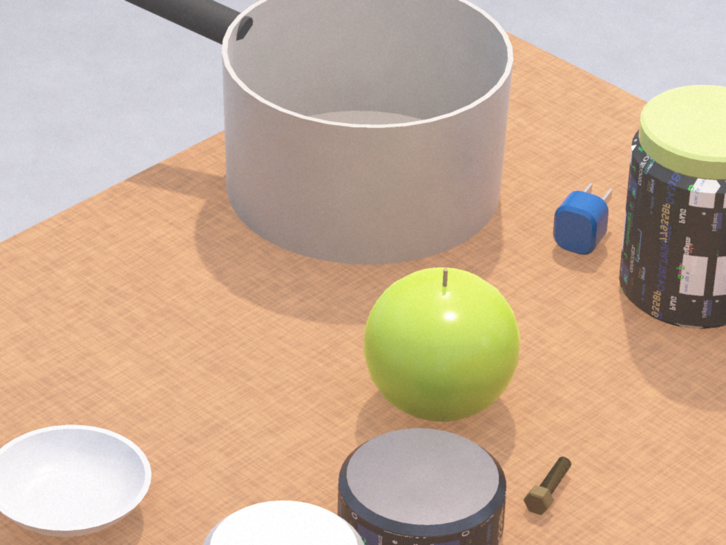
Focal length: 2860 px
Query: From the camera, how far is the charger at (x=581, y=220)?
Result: ~1.65m
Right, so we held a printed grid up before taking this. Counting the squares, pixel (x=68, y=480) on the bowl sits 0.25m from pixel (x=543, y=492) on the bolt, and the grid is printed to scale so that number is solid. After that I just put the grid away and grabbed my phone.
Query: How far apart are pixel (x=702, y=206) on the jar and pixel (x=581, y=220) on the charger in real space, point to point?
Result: ~0.11m
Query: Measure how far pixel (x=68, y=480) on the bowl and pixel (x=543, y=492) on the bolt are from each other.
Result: 0.25m
